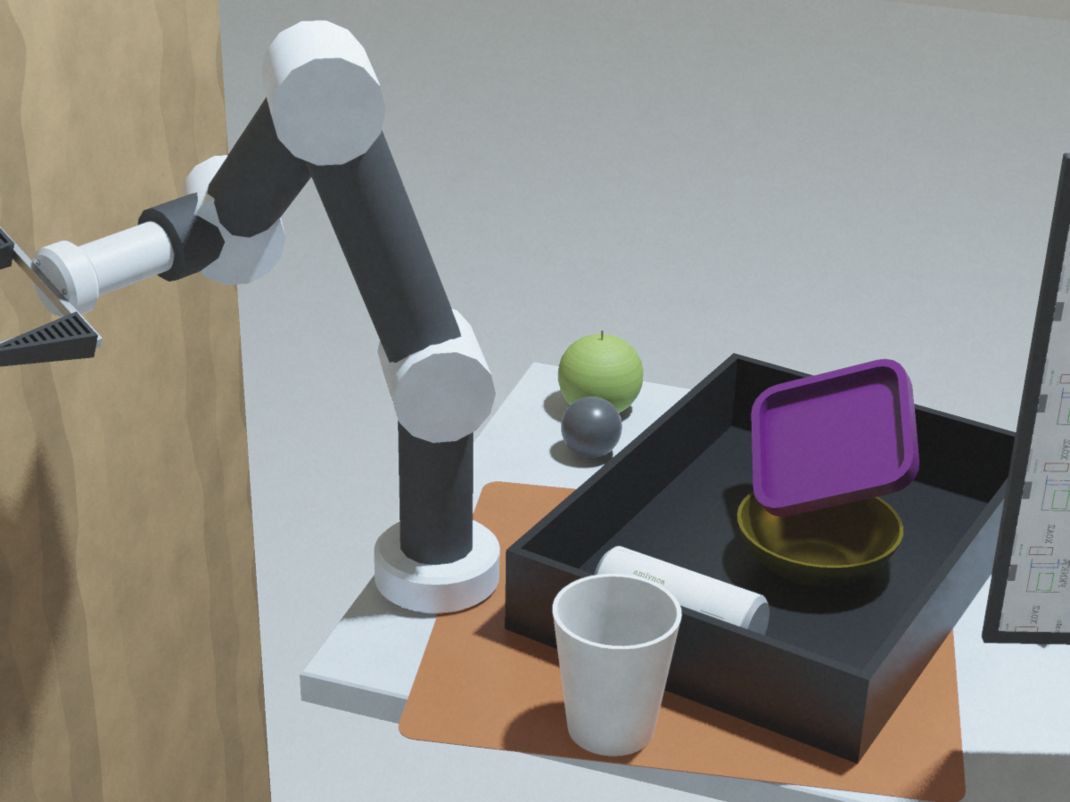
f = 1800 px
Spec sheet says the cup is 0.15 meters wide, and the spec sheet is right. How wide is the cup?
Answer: From what you told me, 0.15 meters.
